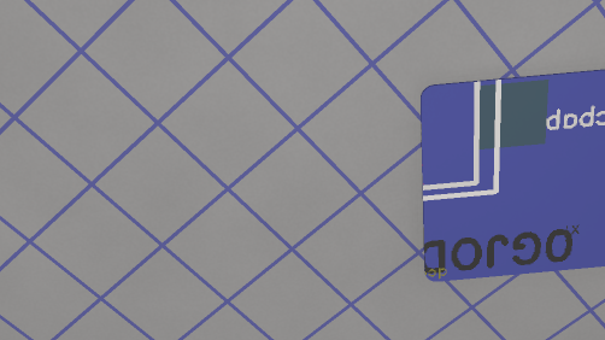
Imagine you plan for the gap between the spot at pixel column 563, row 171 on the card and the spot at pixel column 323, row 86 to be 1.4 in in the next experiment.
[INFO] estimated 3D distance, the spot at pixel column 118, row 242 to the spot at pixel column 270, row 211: 1.6 in
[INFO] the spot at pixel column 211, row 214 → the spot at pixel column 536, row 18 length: 3.6 in
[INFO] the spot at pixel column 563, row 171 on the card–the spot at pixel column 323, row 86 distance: 2.5 in
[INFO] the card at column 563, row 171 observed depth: 6.5 in
